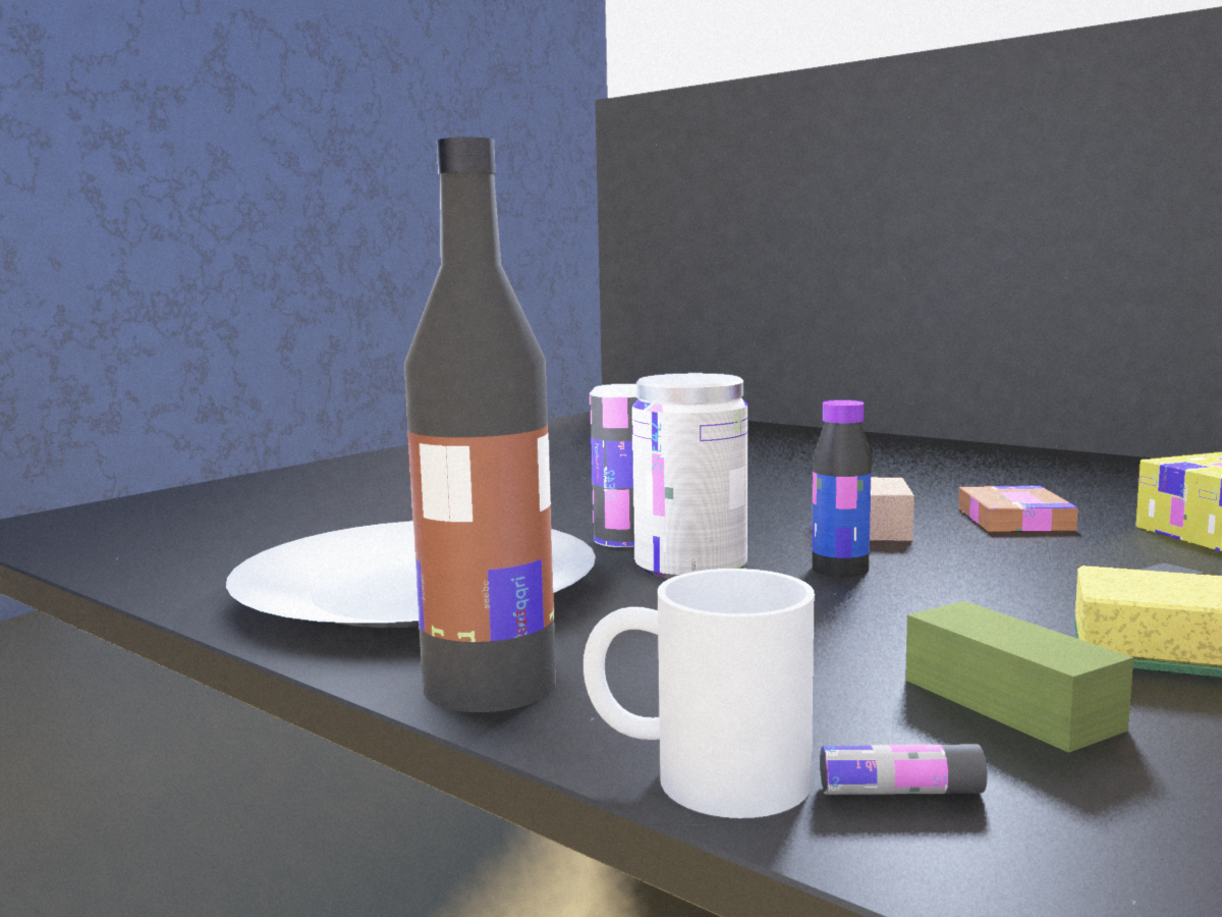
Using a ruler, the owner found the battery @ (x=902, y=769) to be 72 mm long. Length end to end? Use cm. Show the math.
Physical size = 7.2 cm (given)
Answer: 7.2 cm
